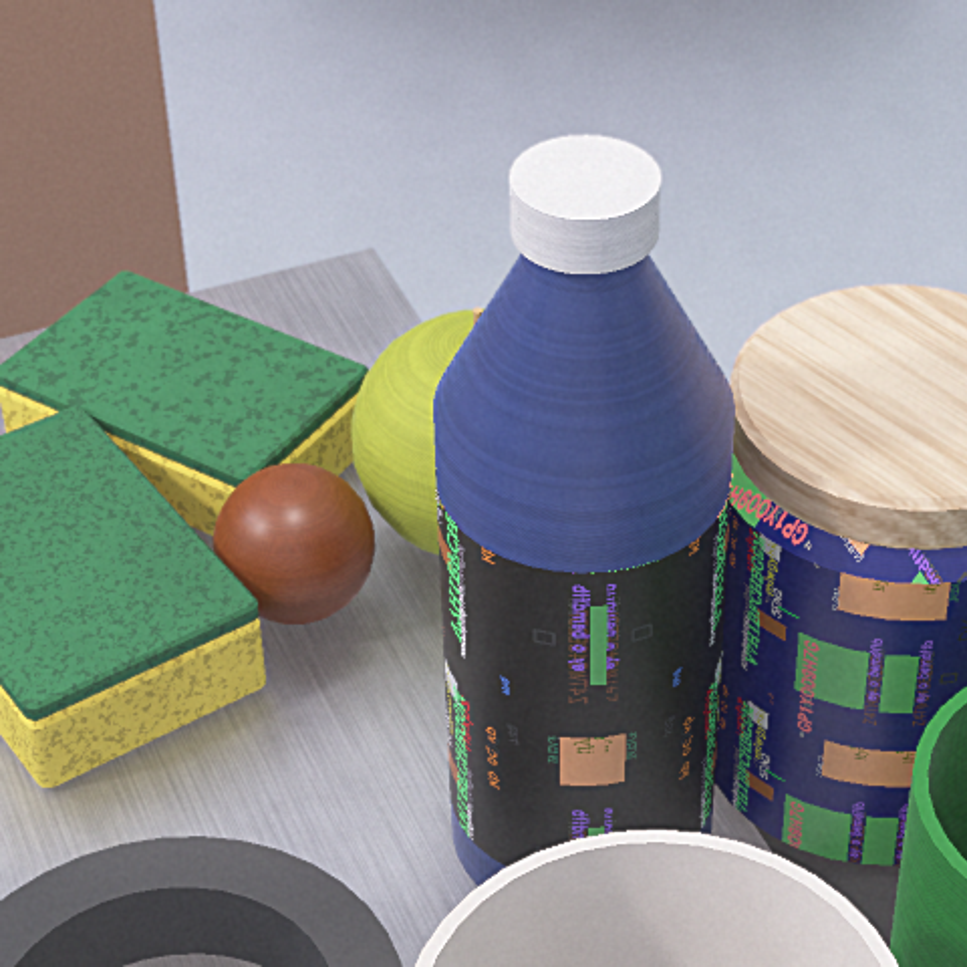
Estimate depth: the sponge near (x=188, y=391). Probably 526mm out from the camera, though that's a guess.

704mm

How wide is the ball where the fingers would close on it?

38mm

